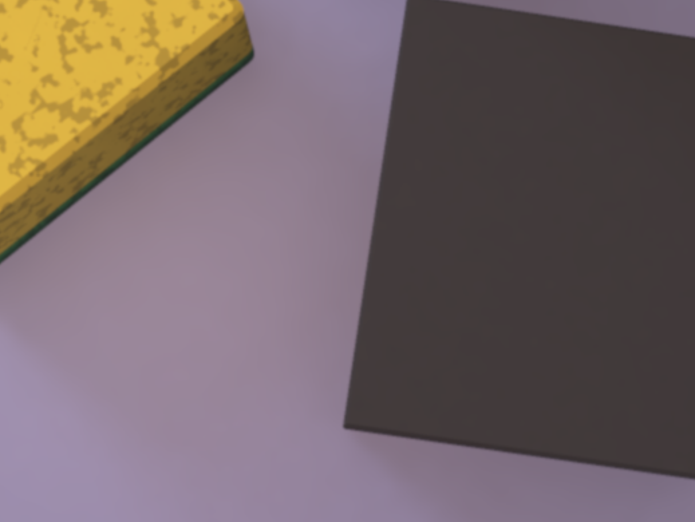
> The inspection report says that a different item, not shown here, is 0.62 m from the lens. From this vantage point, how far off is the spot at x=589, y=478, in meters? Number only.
0.31
